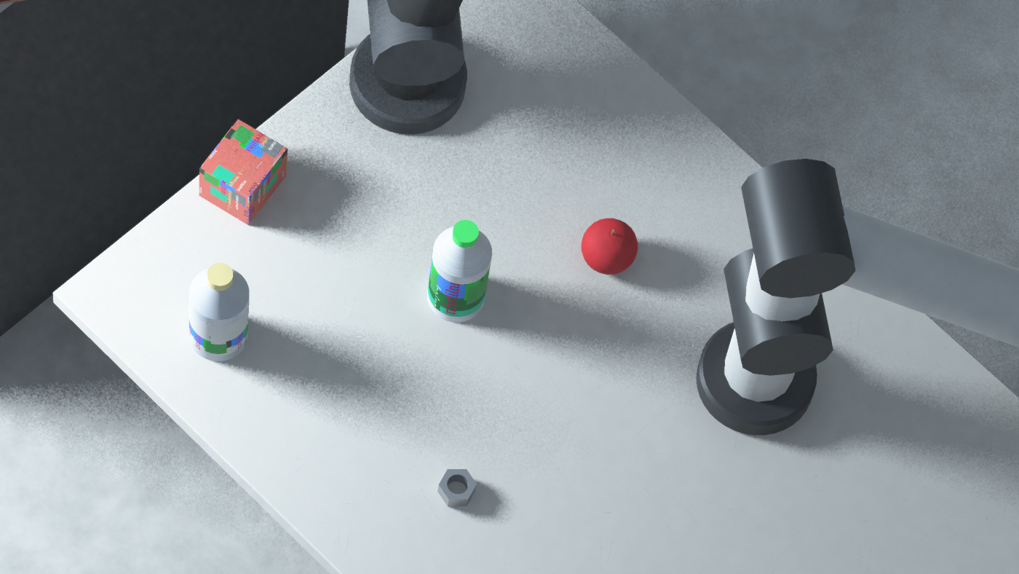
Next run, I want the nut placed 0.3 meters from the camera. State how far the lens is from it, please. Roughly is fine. 4.4 meters
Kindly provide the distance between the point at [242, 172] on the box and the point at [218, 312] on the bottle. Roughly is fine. 0.2 meters
